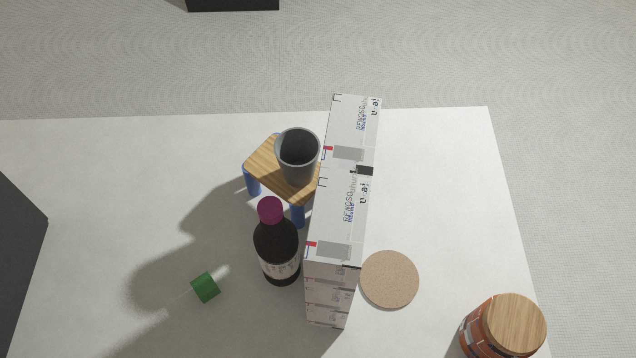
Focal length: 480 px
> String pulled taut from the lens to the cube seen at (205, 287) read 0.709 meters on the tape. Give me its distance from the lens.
0.709 meters
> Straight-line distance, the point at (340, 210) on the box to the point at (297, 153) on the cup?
around 0.268 meters
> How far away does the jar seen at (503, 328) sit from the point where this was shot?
around 0.595 meters
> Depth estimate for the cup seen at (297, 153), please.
around 0.727 meters
